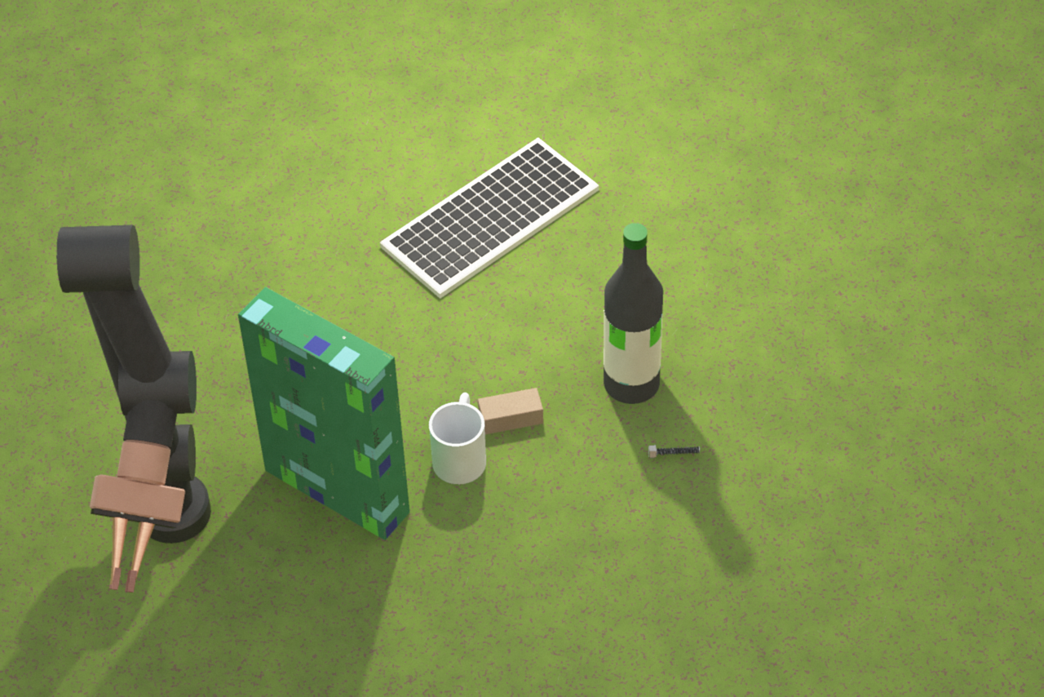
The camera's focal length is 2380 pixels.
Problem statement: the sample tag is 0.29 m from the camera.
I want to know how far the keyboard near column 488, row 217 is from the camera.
3.38 m
